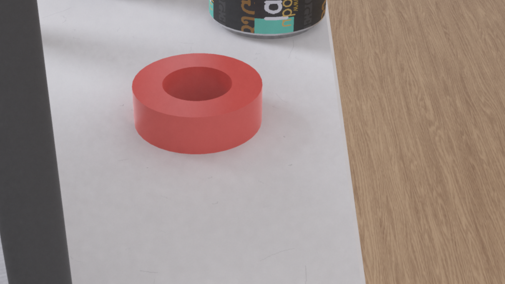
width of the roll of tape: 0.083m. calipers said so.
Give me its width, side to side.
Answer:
0.083m wide.
